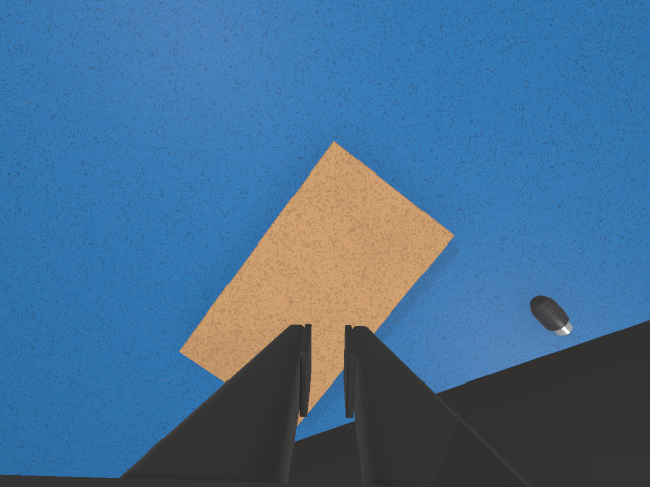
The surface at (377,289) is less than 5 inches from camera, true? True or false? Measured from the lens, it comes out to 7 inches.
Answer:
False
